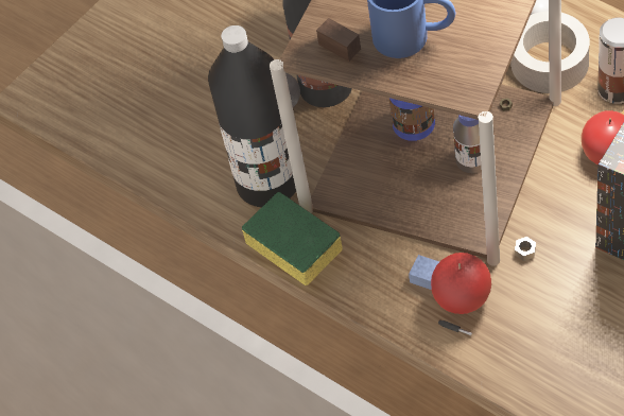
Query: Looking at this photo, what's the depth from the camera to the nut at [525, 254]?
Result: The distance from the camera to the nut at [525, 254] is 2.13 m.
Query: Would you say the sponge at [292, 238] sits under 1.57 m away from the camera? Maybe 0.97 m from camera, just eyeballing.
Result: No.
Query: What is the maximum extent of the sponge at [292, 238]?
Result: The true length of the sponge at [292, 238], not its pixel size, is 0.12 m.
